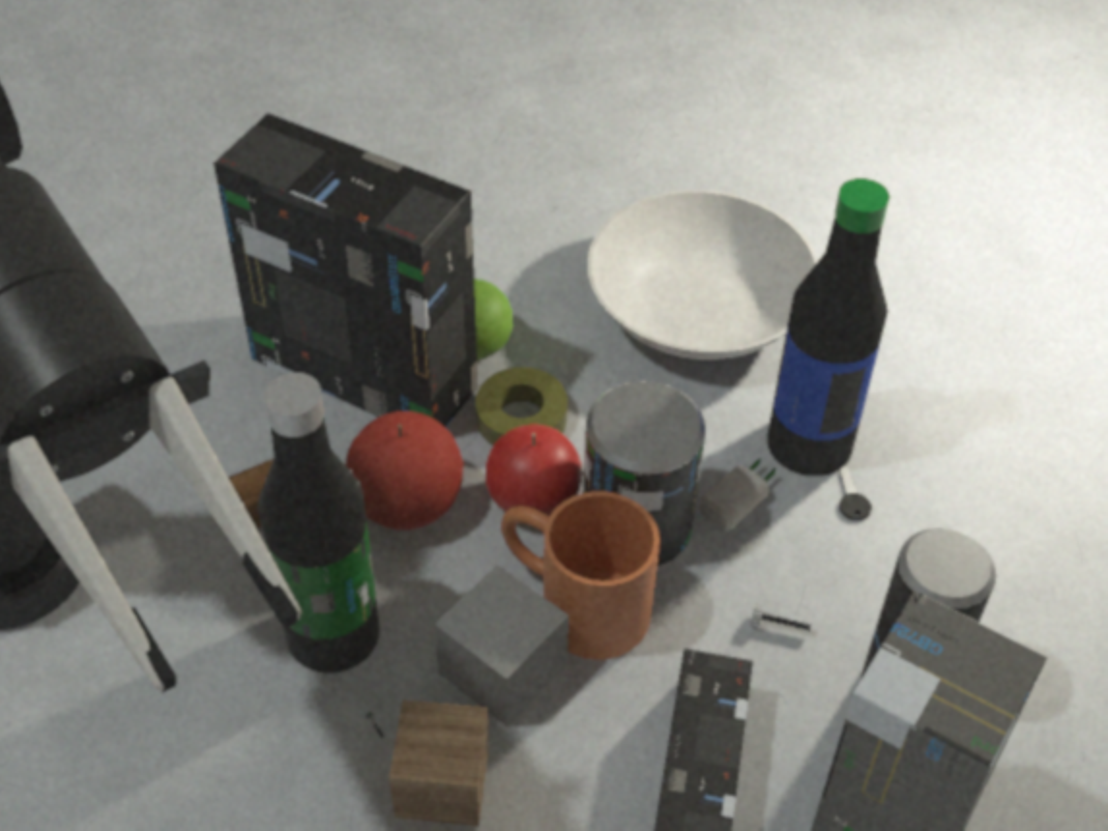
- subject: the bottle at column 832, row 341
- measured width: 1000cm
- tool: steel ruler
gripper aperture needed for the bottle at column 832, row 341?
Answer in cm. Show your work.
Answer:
1000cm can't be right, so I'll go by the picture.
Depth ~ 96.1 cm
Edges: (790, 315), (880, 338)
Apparent size = sqrt((880 - 790)**2 + (338 - 315)**2) = 93 px
Focal length ~ 1530 px
Actual size = depth * apparent size / focal length = 96.1 * 93 / 1530 = 5.8 cm
